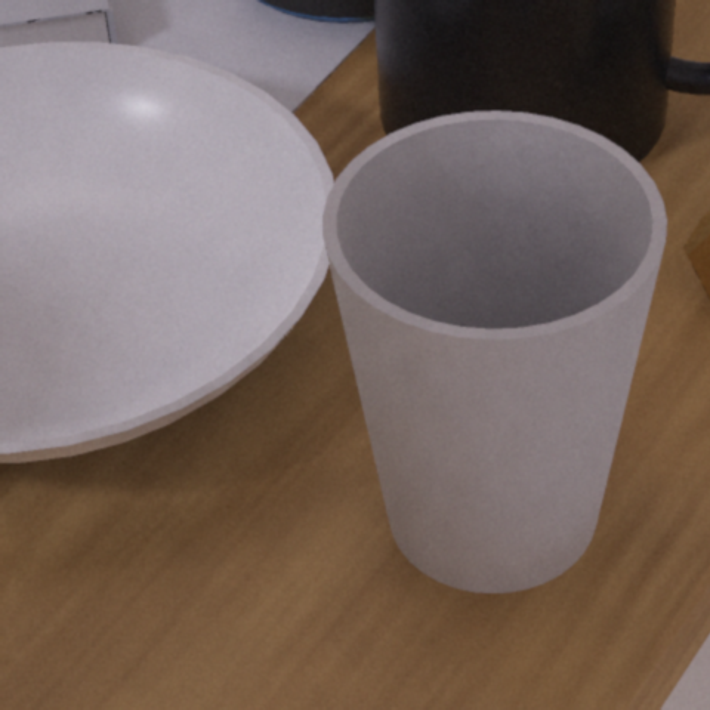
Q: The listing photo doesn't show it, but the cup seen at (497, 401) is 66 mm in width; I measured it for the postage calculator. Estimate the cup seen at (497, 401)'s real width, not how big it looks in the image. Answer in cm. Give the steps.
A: Actual span = 6.6 cm (given)
There's nothing to calculate: the width is 6.6 cm.
